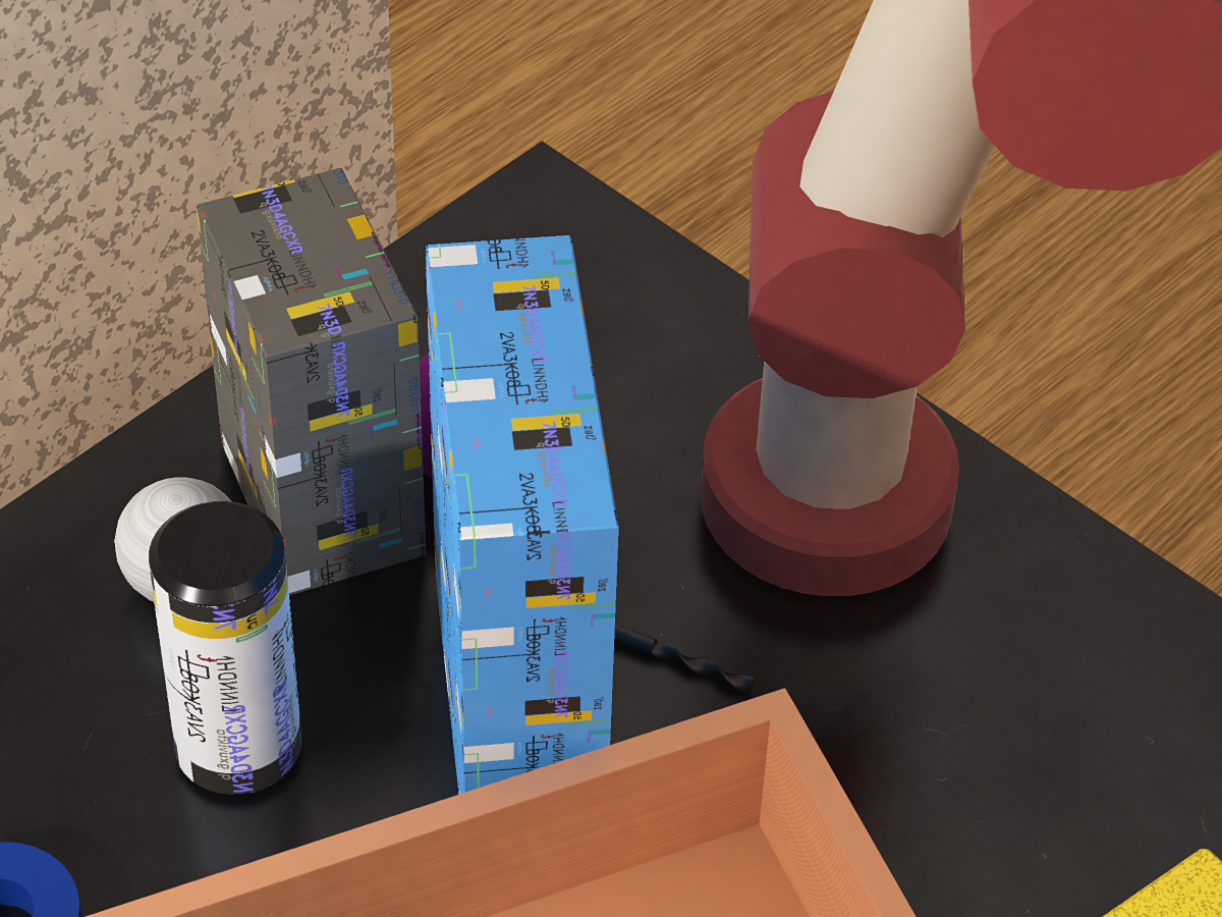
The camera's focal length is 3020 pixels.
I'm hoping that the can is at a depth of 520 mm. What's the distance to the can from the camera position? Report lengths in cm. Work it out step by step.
True size ~ 5.2 cm
Edge pixels: (162, 655), (292, 641)
Size in the image = sqrt((292 - 162)**2 + (655 - 641)**2) = 131 px
Depth = focal length * true size / size in the image = 3020 * 5.2 / 131 = 119.9 cm
